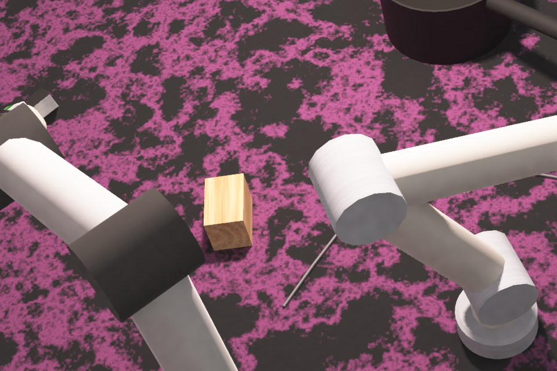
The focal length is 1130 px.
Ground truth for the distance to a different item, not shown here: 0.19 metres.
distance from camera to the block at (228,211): 1.289 metres
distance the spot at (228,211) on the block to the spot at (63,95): 0.37 metres
